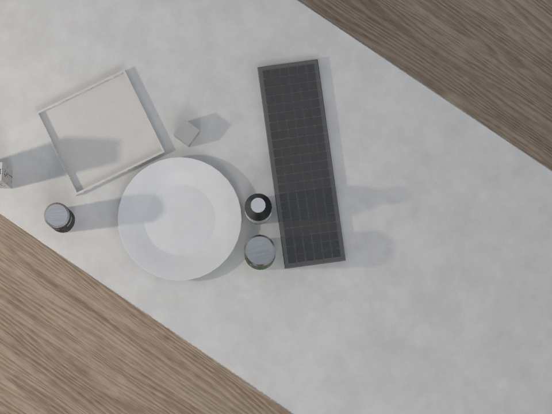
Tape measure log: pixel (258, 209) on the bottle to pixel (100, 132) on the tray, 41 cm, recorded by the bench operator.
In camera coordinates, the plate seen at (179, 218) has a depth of 458 cm.
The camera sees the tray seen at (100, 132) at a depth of 460 cm.
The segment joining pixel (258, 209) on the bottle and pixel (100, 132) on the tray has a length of 41 cm.
